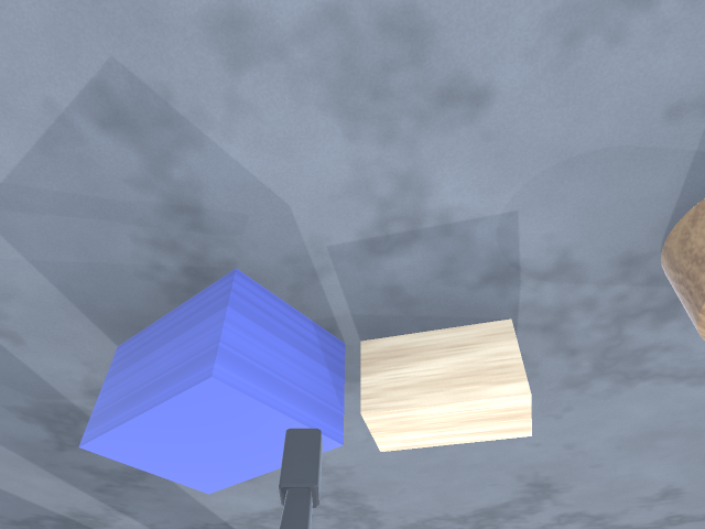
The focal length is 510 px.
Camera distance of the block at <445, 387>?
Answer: 18.1 centimeters
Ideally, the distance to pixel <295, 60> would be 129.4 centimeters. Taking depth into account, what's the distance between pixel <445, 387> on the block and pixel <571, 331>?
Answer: 5.8 centimeters
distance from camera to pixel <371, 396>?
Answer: 18.7 centimeters
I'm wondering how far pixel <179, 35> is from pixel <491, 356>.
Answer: 14.2 centimeters
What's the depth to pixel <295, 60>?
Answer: 12.2 centimeters
